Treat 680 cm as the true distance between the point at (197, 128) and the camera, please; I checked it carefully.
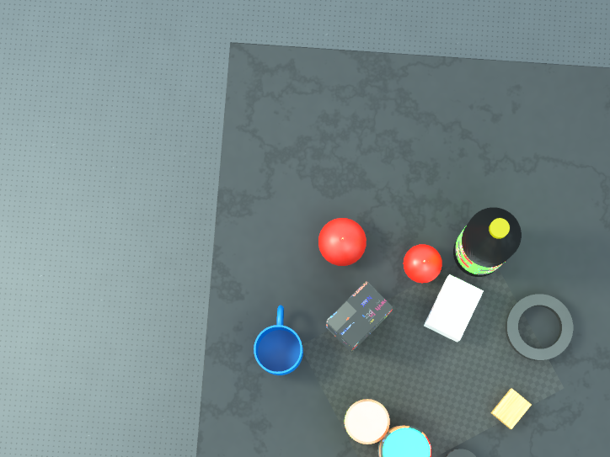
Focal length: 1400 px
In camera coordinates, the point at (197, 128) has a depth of 680 cm.
